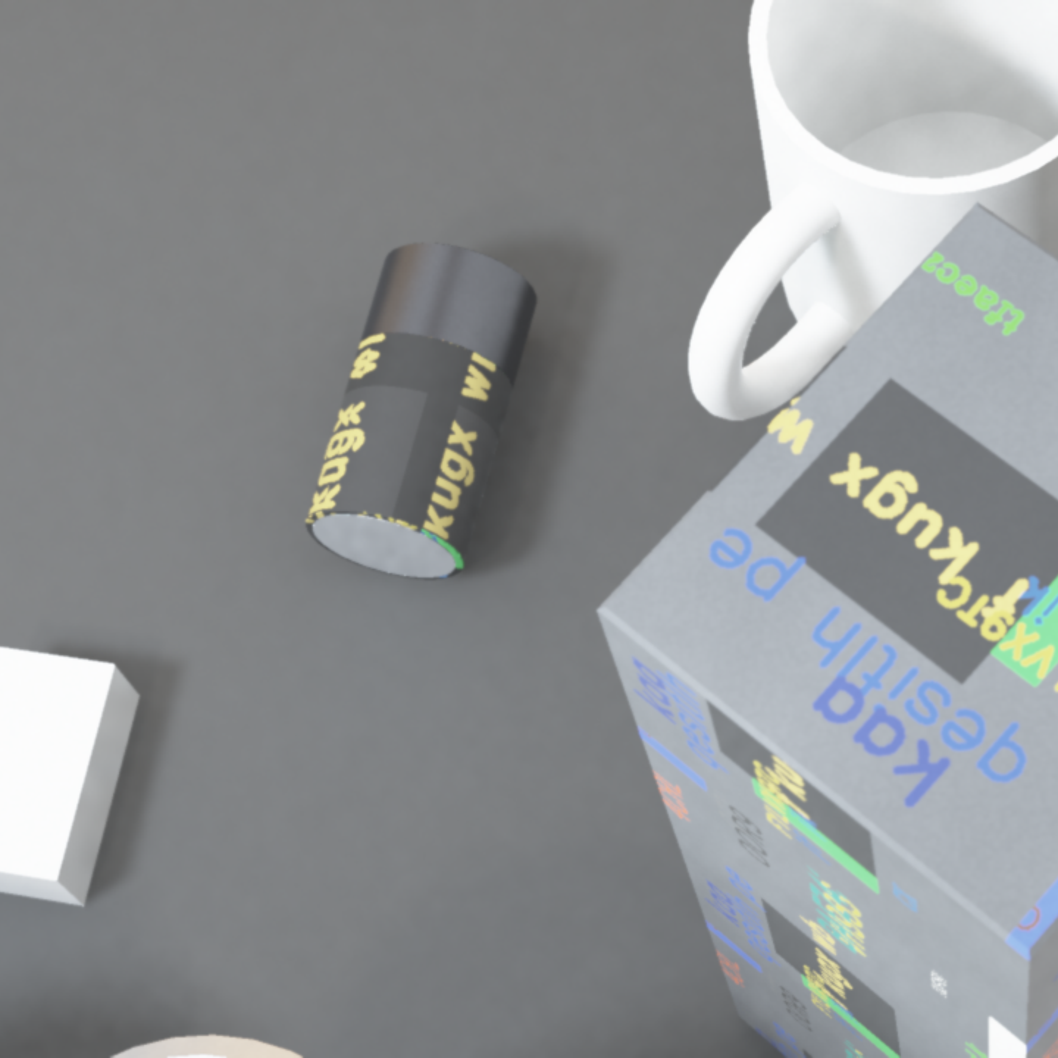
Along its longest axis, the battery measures 7cm.
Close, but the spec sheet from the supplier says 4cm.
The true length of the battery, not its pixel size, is 4cm.
